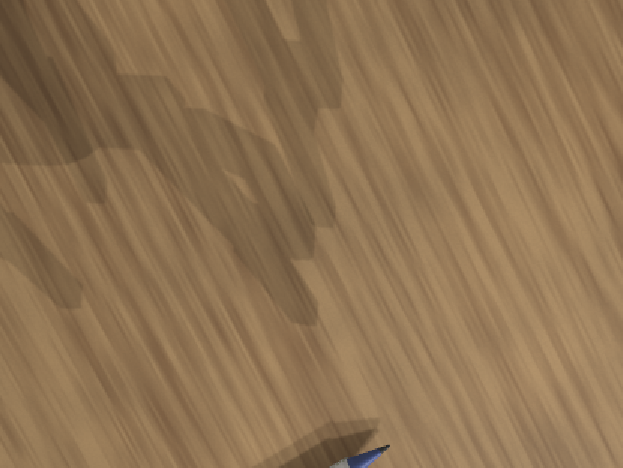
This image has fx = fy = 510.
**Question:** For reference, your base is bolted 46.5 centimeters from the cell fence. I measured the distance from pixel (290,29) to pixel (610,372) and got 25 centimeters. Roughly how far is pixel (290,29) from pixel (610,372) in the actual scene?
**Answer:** 25 centimeters

